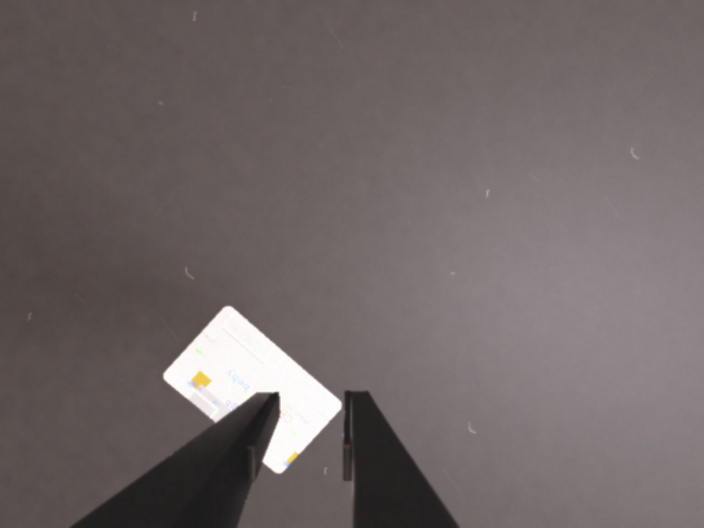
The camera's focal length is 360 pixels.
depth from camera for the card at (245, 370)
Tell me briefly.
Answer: Close to 7.8 in.
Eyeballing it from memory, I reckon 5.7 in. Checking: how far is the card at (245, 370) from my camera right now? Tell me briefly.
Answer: Close to 7.8 in.
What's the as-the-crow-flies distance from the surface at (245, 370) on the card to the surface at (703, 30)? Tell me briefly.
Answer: Looks like 12.6 in.
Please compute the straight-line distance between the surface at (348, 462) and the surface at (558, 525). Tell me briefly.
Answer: Approximately 8.1 in.
